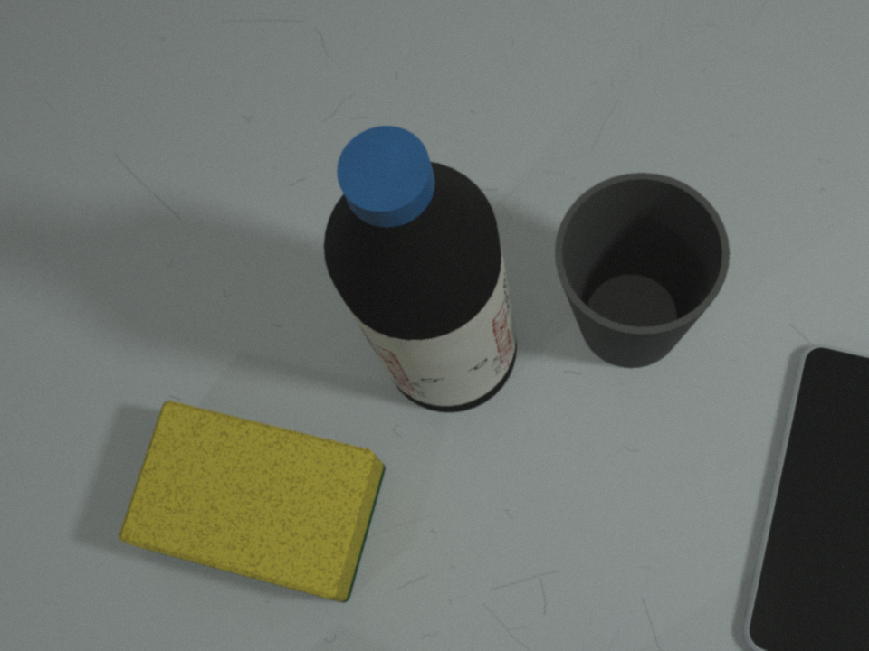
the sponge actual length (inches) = 4
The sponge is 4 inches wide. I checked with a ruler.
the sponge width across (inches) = 4
